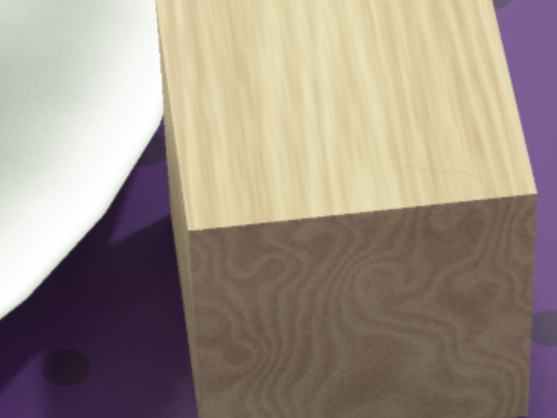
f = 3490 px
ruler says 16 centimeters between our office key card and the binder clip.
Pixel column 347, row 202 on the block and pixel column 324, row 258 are 1.1 centimeters apart.
